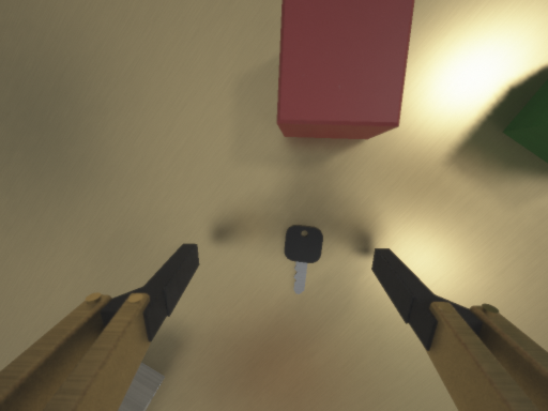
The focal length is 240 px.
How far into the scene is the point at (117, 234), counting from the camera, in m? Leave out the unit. 0.158
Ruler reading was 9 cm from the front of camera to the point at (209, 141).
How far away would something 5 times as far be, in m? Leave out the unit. 0.45
